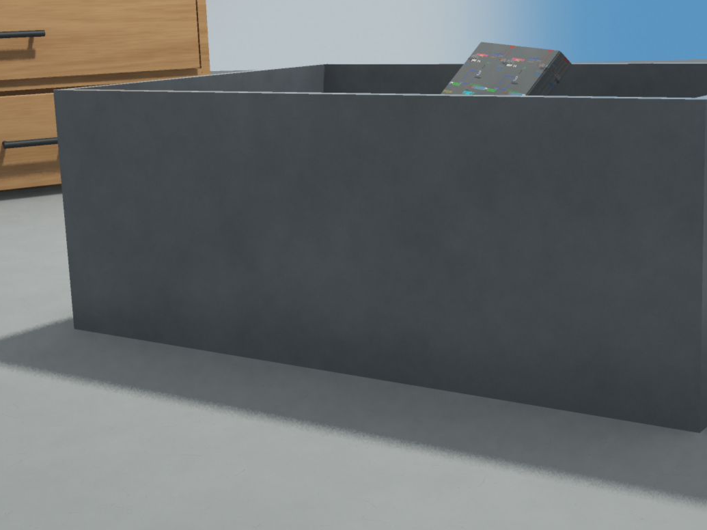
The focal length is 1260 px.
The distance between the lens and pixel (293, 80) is 139 centimetres.
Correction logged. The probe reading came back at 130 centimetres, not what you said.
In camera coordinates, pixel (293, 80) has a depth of 130 centimetres.
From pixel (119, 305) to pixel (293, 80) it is 35 centimetres.
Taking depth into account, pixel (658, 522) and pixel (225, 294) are 44 centimetres apart.
